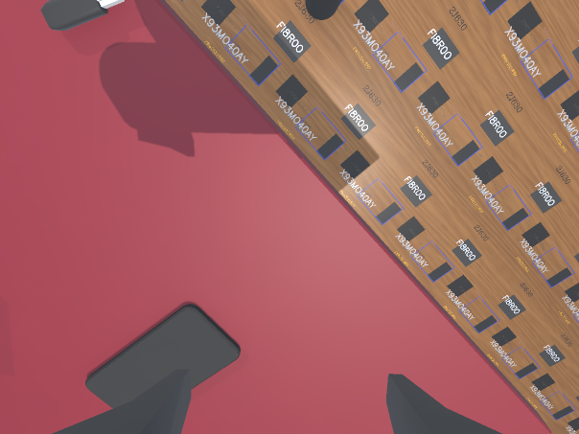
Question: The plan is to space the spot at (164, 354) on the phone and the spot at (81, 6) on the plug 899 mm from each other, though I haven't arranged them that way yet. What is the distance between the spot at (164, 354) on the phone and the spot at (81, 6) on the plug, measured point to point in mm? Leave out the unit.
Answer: 301

